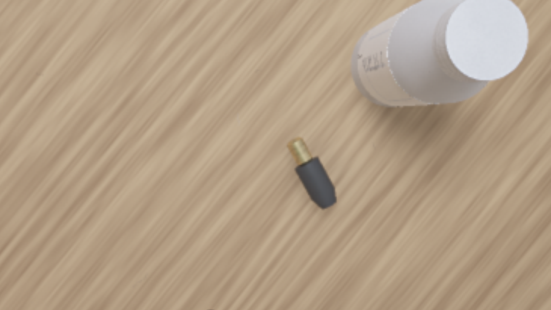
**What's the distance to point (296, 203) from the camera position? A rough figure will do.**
It's 13 inches away.

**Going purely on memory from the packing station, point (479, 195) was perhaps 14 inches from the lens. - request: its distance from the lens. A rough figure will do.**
Roughly 13 inches.

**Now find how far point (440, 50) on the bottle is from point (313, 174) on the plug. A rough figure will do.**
4 inches

